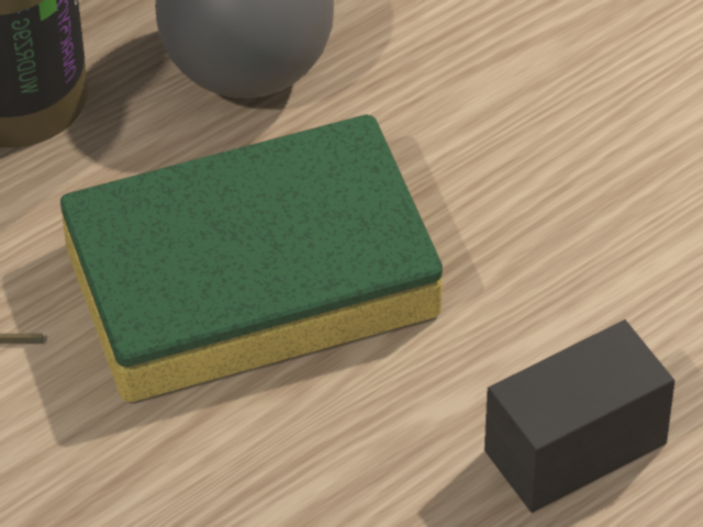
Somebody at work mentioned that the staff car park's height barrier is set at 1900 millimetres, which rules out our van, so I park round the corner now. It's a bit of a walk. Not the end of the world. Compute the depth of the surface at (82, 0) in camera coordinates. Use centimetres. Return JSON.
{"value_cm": 102.2}

